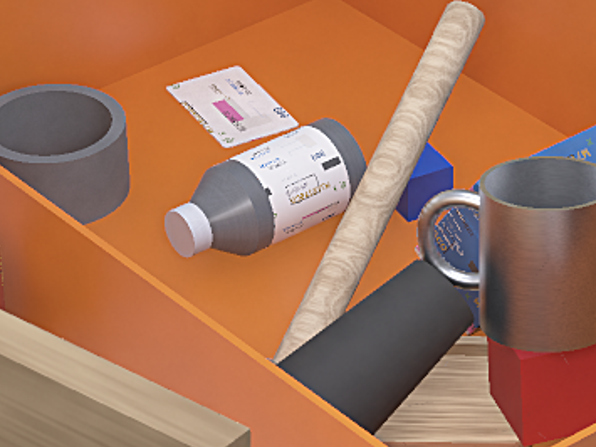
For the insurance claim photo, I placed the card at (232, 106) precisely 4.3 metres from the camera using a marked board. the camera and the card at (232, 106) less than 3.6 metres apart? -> Nope
